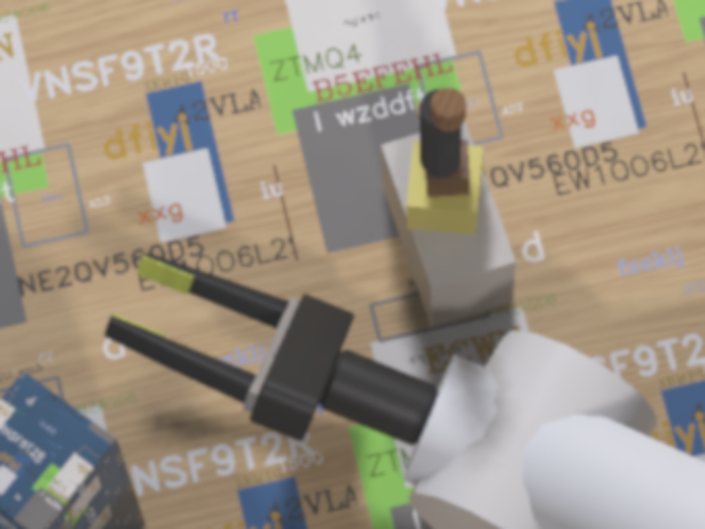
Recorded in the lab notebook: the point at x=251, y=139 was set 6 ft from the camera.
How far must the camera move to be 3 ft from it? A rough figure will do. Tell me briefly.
That would be 3 ft.
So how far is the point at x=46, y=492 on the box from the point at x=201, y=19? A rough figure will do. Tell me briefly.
It comes to 1 ft.
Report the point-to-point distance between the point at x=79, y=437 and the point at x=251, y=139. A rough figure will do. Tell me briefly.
Straight line: 1 ft.
